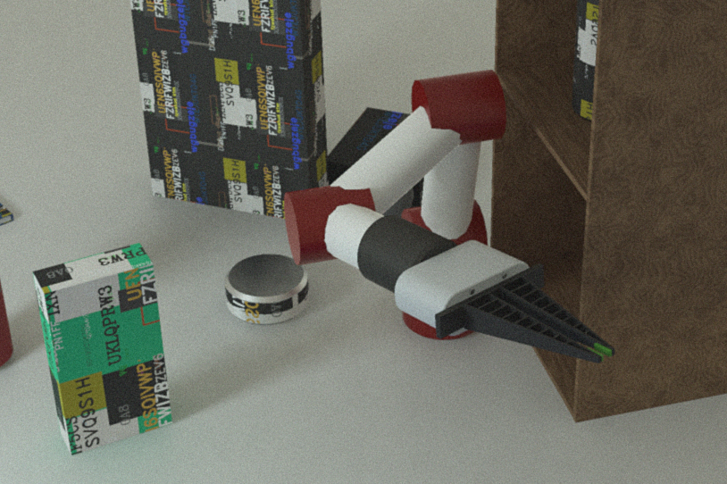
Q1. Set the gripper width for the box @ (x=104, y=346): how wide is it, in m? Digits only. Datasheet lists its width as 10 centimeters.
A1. 0.1

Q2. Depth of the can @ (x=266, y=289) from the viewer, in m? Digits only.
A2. 1.49

